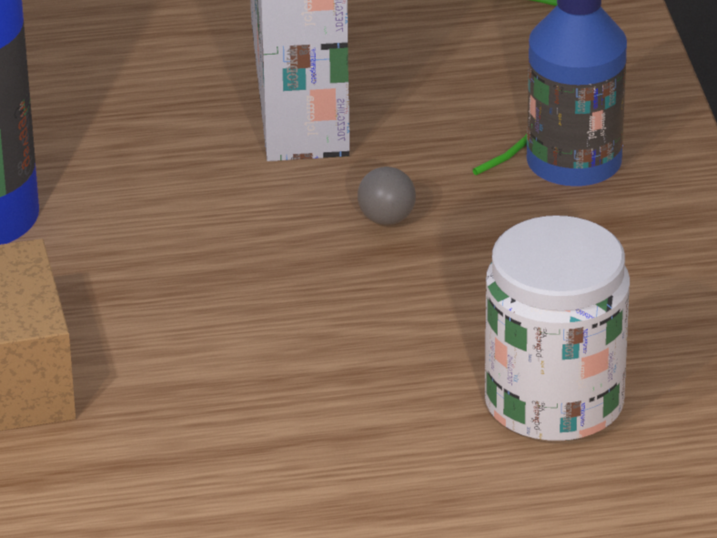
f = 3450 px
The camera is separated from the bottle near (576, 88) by 2.3 m.
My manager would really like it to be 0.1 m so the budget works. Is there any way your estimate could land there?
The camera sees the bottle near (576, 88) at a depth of 2.3 m.
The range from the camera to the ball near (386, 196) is 2.3 m.
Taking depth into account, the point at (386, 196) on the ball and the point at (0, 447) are 0.3 m apart.
